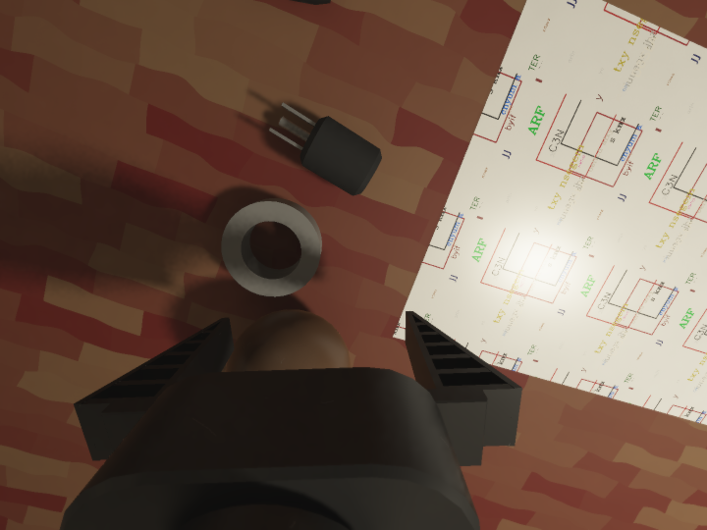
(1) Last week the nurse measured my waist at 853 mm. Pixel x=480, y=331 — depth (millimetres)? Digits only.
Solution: 221
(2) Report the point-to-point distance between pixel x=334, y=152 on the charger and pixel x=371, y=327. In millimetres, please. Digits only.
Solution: 112
